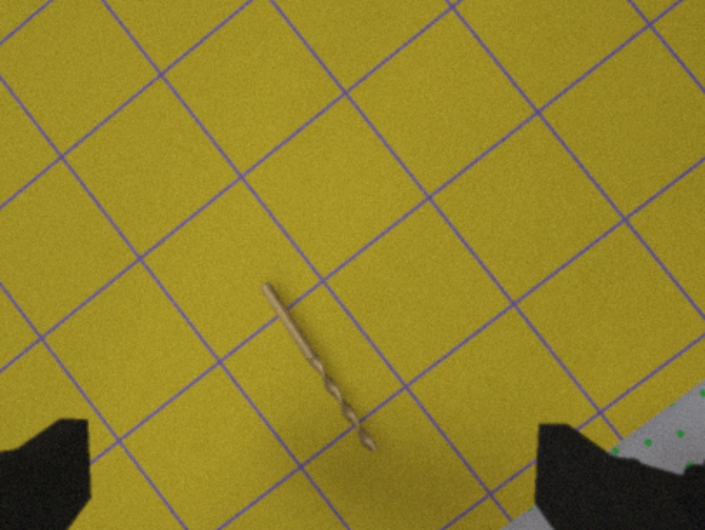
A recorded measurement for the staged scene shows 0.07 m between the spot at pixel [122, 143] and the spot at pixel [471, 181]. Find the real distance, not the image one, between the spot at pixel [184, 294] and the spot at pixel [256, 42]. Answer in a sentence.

In the real scene, the spot at pixel [184, 294] and the spot at pixel [256, 42] are separated by 0.05 m, point to point.

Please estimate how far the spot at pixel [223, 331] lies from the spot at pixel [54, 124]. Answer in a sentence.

As the crow flies, the spot at pixel [223, 331] to the spot at pixel [54, 124] is 0.05 m.

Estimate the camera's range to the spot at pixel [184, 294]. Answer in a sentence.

Along the camera's viewing axis, the spot at pixel [184, 294] is 0.12 m out.

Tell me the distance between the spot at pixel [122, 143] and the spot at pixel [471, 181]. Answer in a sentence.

The spot at pixel [122, 143] and the spot at pixel [471, 181] are 0.07 m apart.

